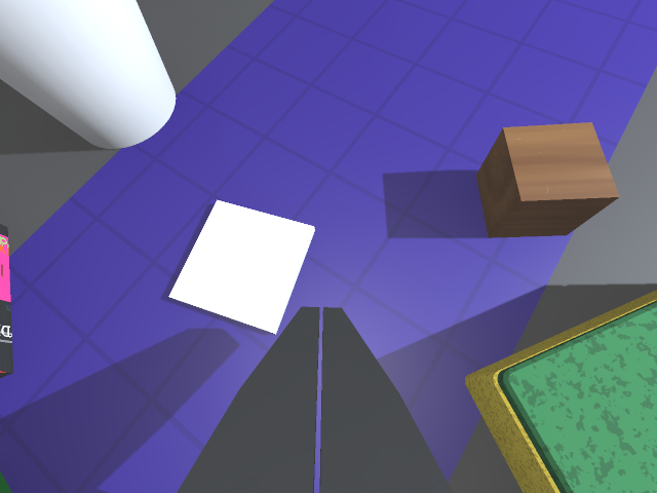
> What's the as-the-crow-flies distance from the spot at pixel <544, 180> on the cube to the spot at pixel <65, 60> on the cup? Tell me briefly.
That's roughly 177 mm.
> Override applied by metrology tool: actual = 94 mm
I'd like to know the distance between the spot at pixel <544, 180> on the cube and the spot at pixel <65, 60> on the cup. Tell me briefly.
According to the information above, 94 mm.
